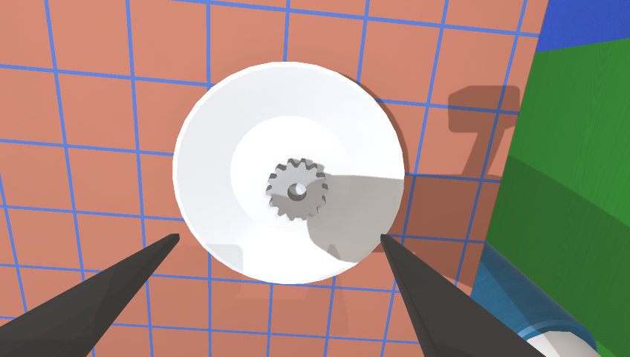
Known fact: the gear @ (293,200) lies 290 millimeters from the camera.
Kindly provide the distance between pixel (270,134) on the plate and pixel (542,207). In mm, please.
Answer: 807 millimeters
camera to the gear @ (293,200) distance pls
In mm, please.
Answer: It's 290 millimeters away.
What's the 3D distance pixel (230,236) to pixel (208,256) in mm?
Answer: 47 millimeters
